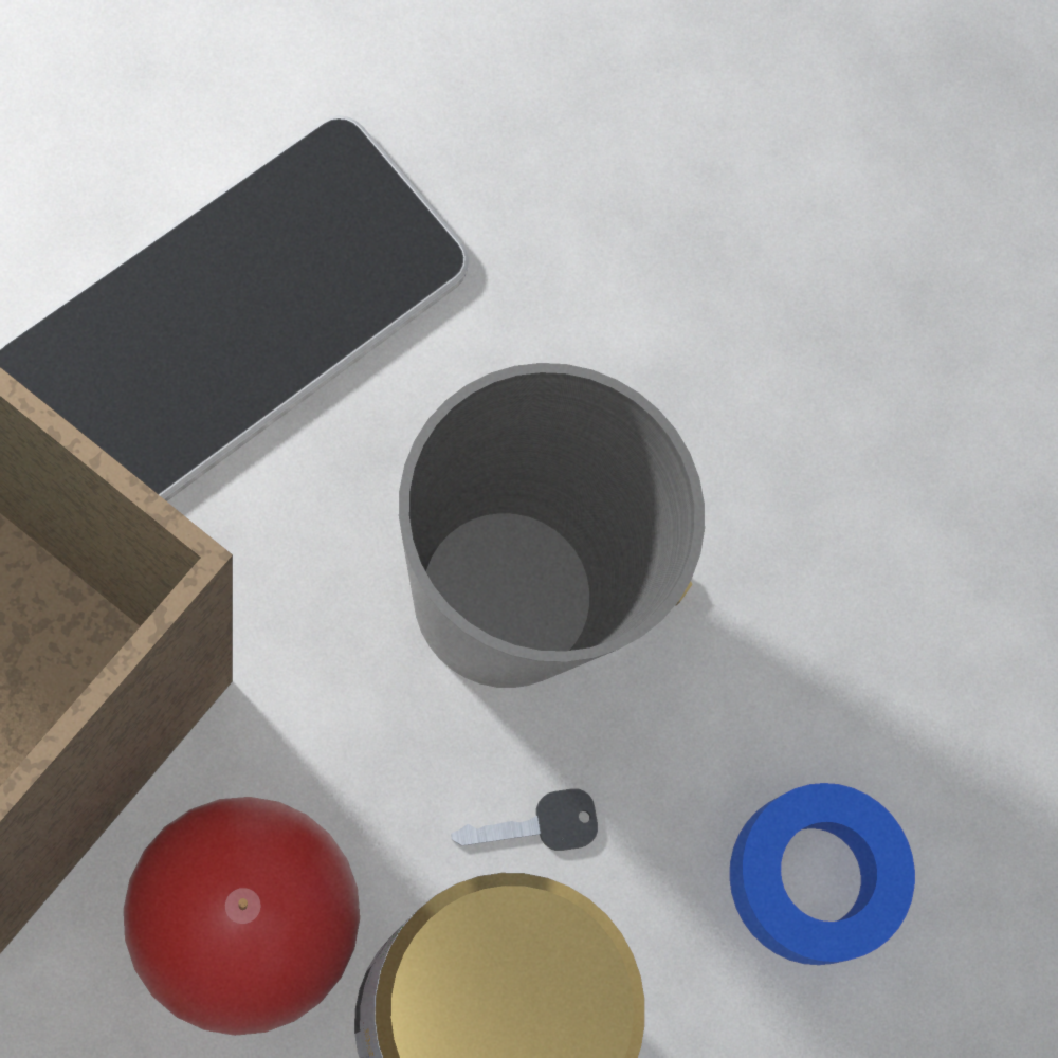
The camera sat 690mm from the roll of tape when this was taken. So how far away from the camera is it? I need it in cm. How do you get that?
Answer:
Distance ≈ 69.0 cm (given)
There's nothing to calculate: the depth is 69.0 cm.
